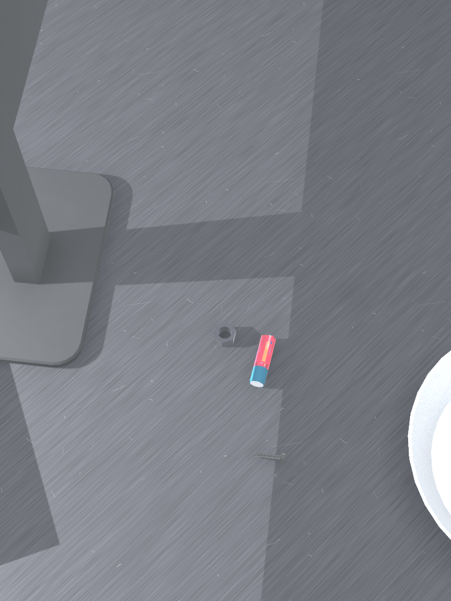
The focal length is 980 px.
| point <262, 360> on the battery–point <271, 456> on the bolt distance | 0.091 m |
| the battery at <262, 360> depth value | 0.924 m |
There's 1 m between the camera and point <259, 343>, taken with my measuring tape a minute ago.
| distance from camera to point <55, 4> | 1.224 m |
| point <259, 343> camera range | 1 m |
